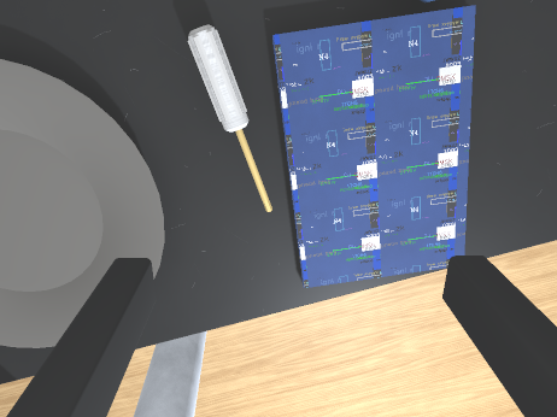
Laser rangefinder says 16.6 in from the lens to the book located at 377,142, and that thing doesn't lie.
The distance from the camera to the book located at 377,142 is 16.6 in.
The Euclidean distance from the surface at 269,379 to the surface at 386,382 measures 21.3 in.
